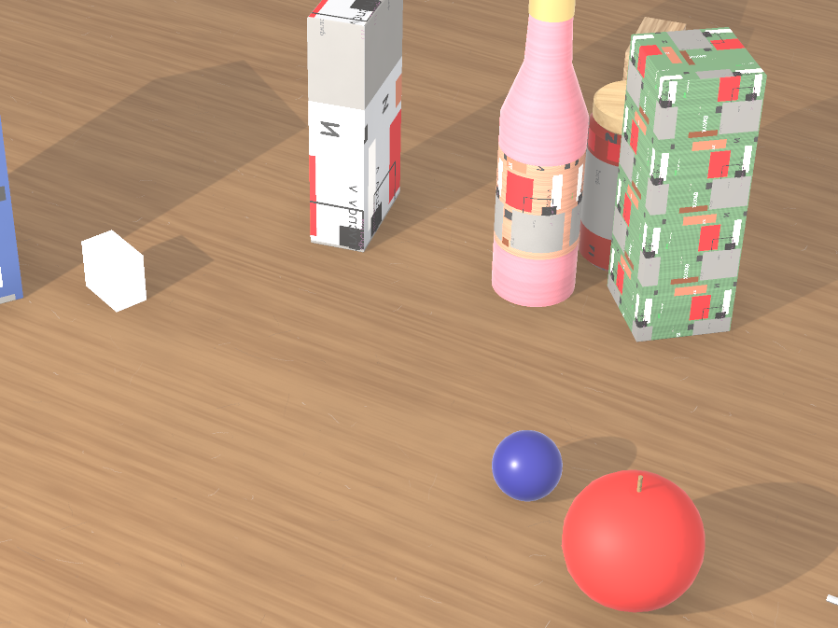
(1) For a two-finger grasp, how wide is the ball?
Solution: Around 42 millimeters
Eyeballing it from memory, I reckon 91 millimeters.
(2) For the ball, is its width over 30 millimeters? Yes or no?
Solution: Yes
